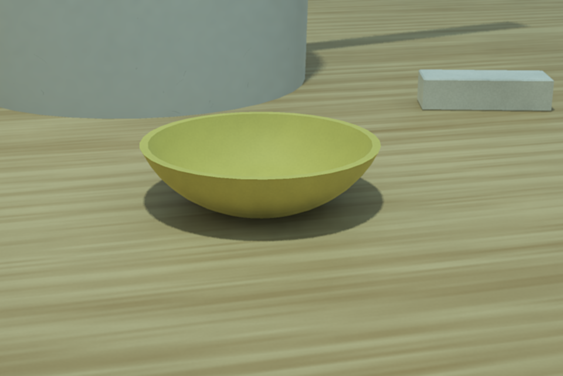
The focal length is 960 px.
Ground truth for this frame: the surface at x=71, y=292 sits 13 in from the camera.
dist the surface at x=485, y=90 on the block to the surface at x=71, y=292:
12.6 in
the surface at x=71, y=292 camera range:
13 in
